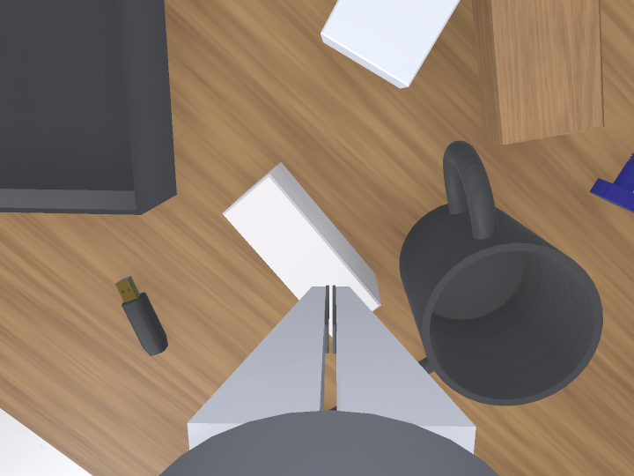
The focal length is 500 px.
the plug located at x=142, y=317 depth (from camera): 27.9 cm.
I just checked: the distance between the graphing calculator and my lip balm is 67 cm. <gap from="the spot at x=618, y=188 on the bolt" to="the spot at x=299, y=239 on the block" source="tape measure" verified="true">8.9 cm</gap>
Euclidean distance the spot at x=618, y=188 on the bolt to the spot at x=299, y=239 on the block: 8.9 cm.
